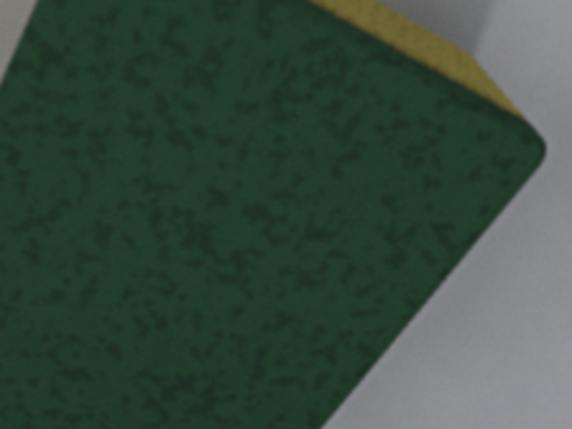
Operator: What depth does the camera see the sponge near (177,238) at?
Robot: 4.1 in
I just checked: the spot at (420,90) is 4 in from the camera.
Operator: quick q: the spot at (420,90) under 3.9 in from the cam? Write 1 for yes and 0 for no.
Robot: 0
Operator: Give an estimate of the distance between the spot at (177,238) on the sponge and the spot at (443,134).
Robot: 1.4 in
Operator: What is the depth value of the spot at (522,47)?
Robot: 5.4 in
